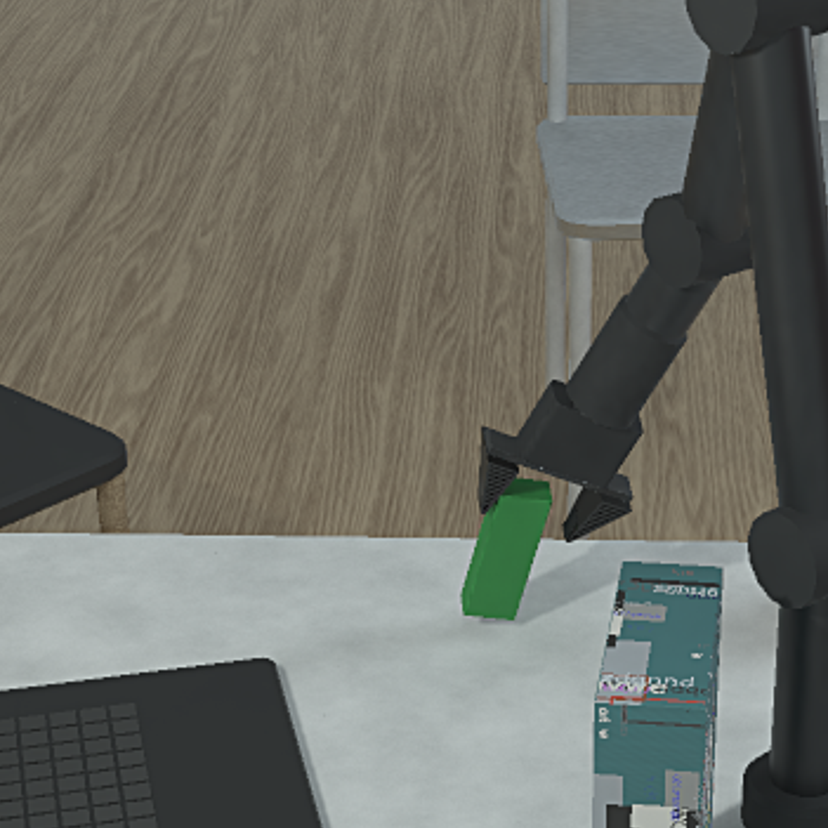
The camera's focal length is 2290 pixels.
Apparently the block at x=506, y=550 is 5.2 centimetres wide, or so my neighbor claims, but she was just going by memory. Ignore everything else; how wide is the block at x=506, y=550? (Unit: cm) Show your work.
Depth ≈ 158.6 cm
Edge pixels: (477, 539), (533, 557)
Apparent span = √((533 - 477)² + (557 - 539)²) = 59 px
Real span = depth × apparent span / focal length = 158.6 × 59 / 2290 = 4.1 cm
